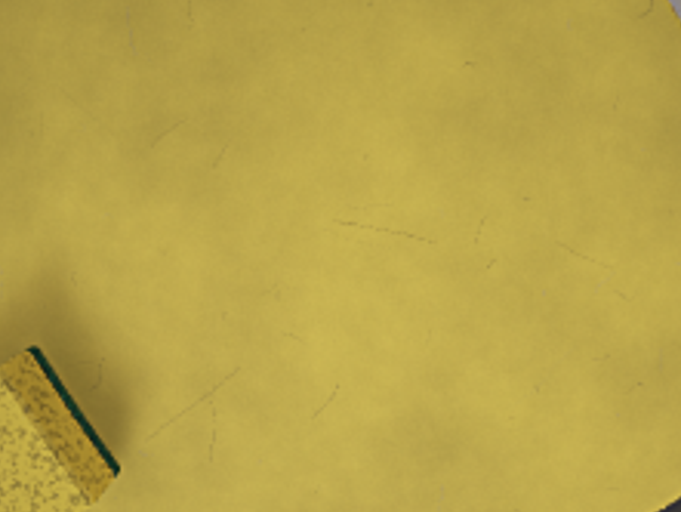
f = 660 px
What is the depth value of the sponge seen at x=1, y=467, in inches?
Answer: 8.9 in
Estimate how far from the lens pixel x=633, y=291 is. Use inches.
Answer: 8.9 in
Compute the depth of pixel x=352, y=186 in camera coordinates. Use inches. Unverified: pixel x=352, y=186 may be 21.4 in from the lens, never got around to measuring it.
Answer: 9 in
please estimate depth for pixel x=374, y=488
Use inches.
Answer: 9.7 in
